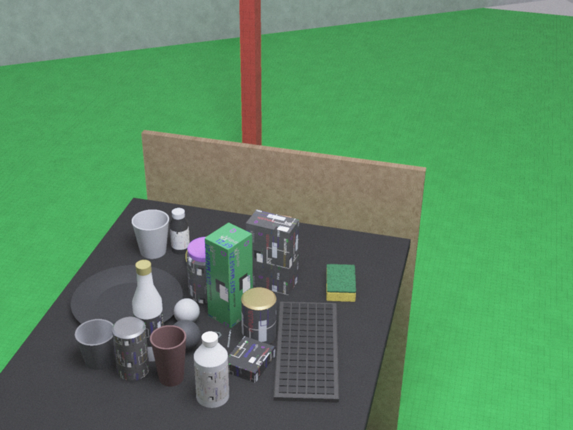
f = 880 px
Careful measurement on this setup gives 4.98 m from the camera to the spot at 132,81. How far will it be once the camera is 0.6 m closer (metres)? 4.38
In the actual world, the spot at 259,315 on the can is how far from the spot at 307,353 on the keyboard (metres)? 0.13
